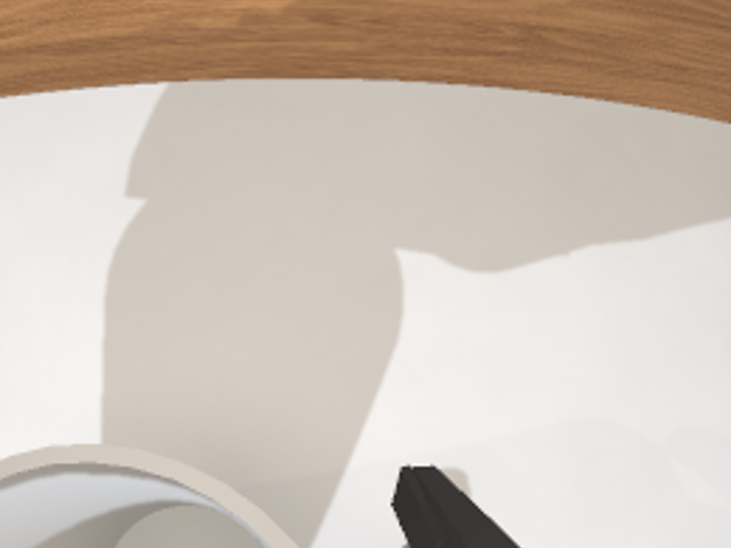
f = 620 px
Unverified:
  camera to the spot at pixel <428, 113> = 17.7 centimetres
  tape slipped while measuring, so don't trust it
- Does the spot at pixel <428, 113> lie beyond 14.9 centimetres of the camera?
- yes
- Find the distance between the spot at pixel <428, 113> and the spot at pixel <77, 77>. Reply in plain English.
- ~29.6 centimetres
